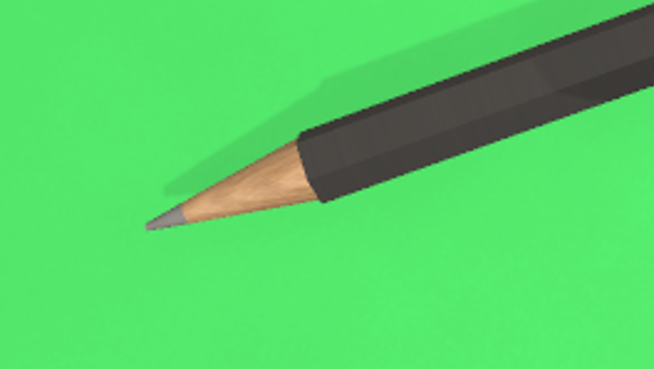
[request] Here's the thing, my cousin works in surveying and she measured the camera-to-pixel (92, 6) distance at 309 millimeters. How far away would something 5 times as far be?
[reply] 1545 millimeters
